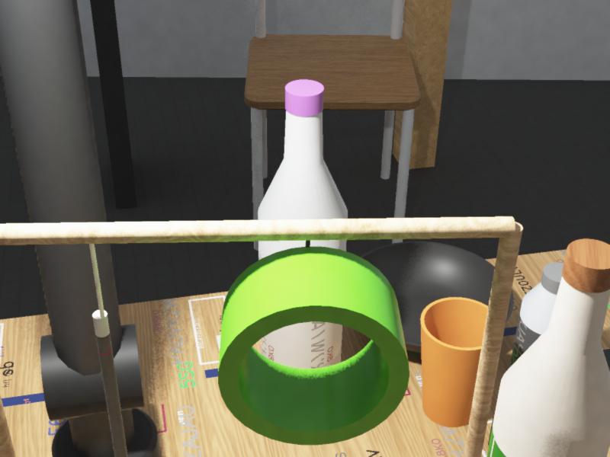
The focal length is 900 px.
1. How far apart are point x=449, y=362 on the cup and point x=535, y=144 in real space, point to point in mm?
2348 mm.
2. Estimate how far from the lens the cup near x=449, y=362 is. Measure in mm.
757 mm.
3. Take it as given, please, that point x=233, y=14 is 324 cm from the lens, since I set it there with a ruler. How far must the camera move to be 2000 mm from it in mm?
1240 mm.
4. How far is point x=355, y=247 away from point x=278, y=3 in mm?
1152 mm.
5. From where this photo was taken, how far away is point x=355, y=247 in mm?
2486 mm.
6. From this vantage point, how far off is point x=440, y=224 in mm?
456 mm.
